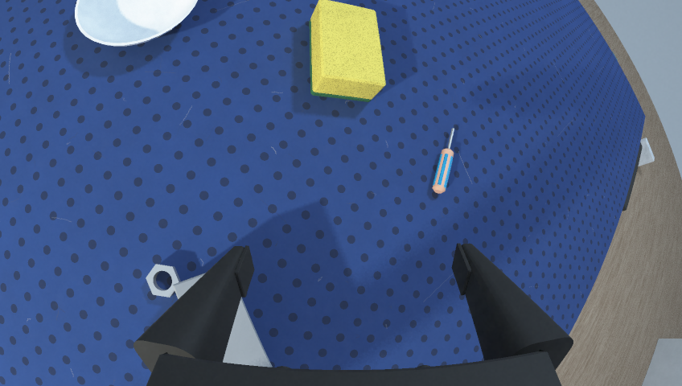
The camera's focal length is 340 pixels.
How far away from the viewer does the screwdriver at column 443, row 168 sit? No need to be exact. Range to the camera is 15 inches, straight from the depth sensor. 15 inches
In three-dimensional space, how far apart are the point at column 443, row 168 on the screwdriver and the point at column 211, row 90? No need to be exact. 11 inches
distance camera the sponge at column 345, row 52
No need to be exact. 13 inches
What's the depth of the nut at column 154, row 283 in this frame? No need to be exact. 10 inches
